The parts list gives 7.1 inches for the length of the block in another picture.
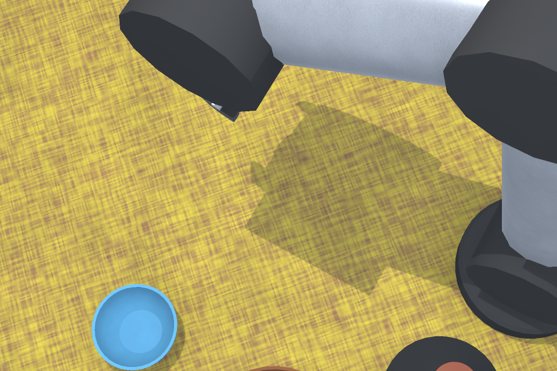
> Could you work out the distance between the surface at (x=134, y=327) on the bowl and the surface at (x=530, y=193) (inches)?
17.9 inches
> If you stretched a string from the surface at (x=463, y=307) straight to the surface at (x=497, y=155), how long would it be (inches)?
6.6 inches
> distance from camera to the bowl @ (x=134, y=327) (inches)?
36 inches
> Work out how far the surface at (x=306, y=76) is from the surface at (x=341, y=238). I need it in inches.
7.4 inches
